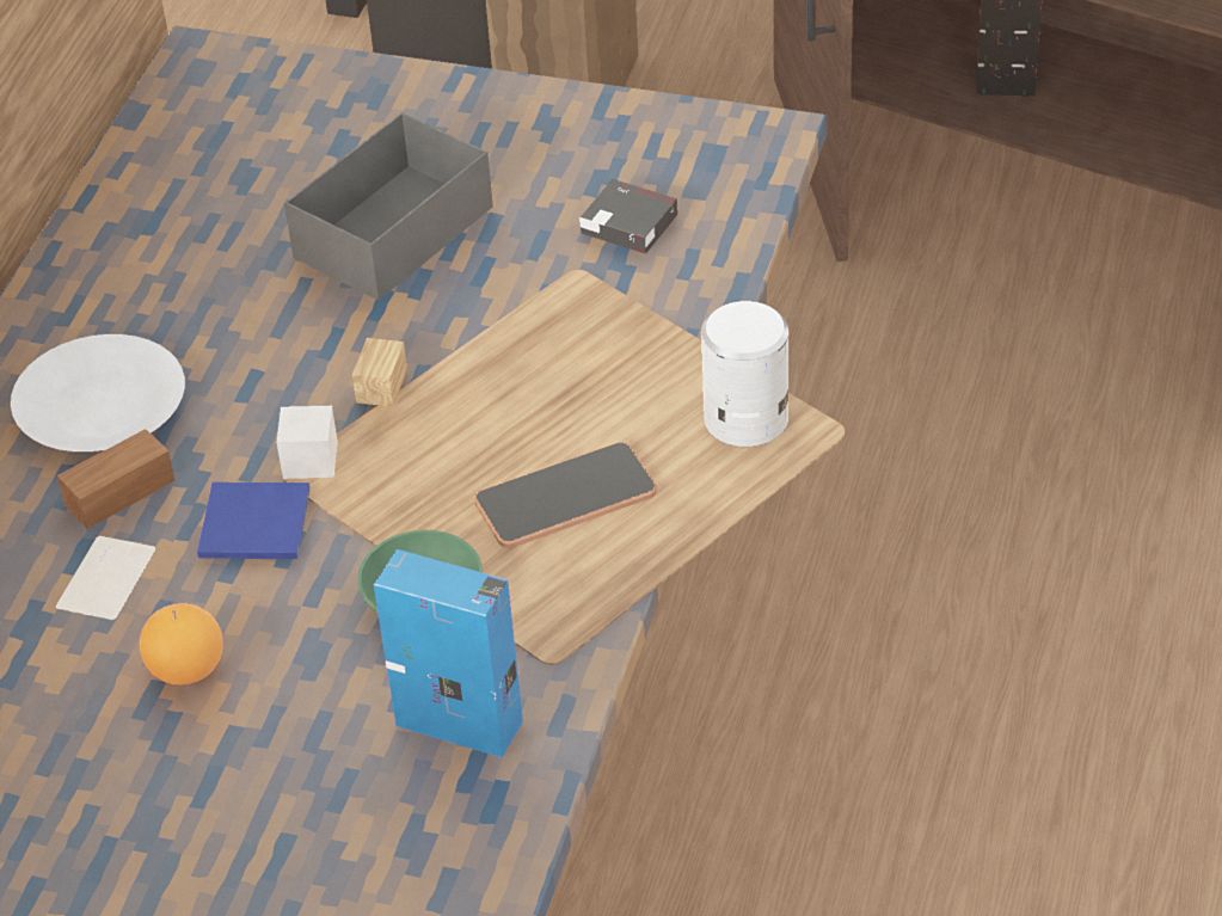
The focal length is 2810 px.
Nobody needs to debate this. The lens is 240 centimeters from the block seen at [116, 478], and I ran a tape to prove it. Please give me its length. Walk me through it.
Depth = 240.0 cm, as given
Edge pixels: (66, 505), (166, 450)
Size in pixels = sqrt((166 - 66)^2 + (505 - 450)^2) = 114 px
Real size = depth * size in pixels / focal length = 240.0 * 114 / 2810 = 9.7 cm
